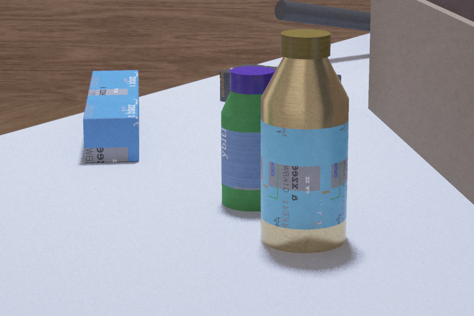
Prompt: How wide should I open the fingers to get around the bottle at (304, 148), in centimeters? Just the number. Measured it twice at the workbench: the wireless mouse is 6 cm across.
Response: 5.2

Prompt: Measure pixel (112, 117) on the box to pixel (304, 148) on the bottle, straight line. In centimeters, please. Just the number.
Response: 24.1

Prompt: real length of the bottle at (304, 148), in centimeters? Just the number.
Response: 13.4

